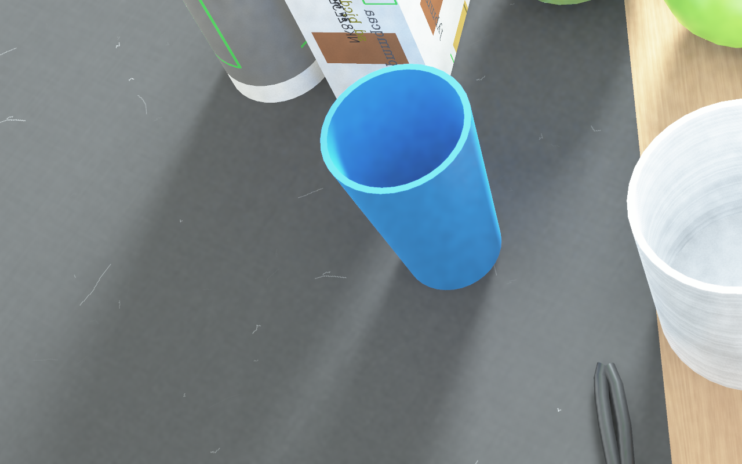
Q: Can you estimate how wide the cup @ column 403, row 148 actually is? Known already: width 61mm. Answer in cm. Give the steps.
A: True span ≈ 6.1 cm (given)
There's nothing to calculate: the width is 6.1 cm.
